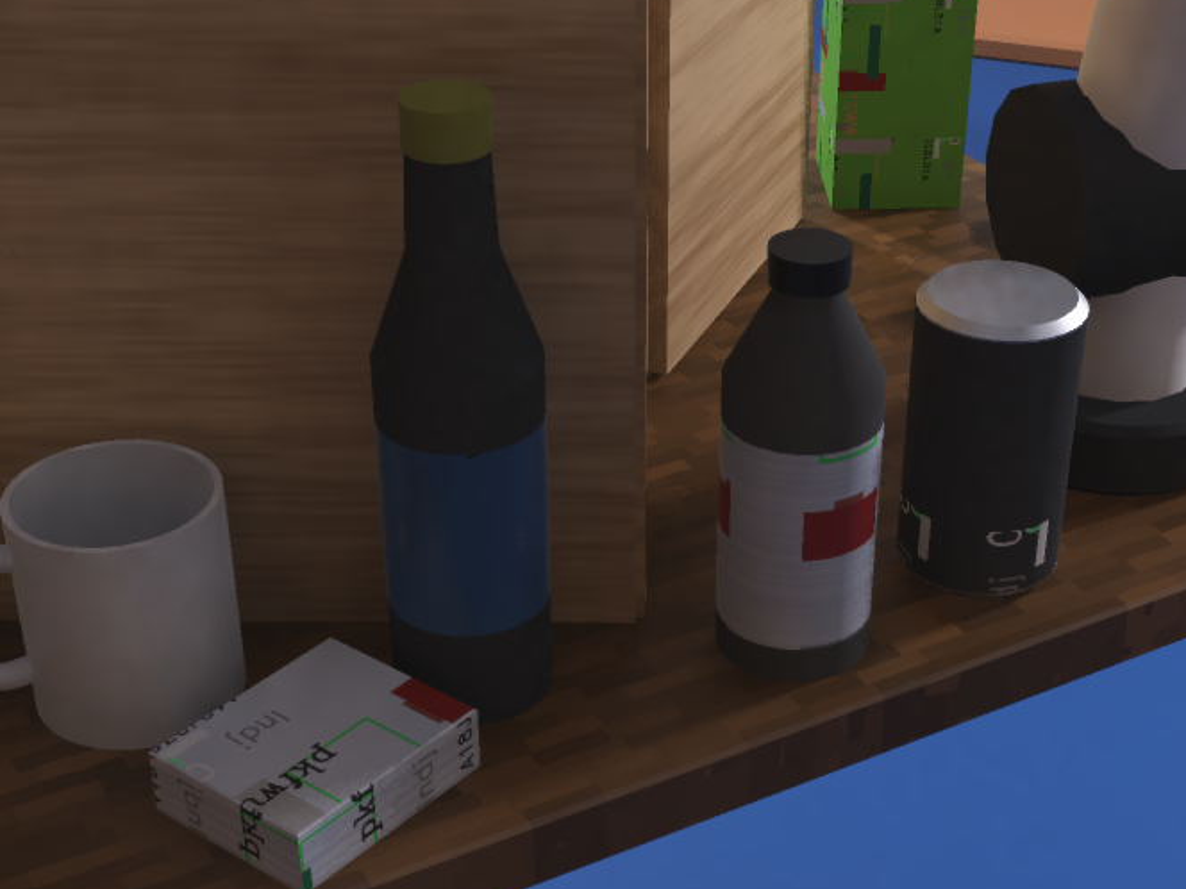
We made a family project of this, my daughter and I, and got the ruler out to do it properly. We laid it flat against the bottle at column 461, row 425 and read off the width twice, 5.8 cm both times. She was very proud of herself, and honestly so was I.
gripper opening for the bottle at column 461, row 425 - 5.8 cm
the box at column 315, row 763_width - 9.1 cm
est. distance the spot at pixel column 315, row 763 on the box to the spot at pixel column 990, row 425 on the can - 28.2 cm
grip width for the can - 6.4 cm
